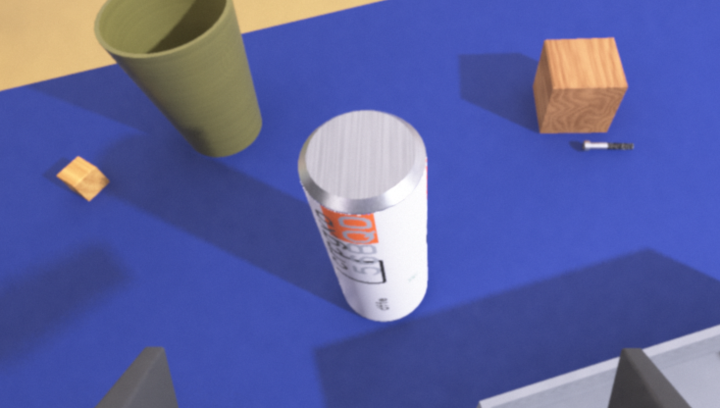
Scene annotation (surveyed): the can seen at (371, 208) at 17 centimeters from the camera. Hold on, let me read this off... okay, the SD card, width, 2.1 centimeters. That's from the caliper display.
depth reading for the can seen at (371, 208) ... 17 centimeters.
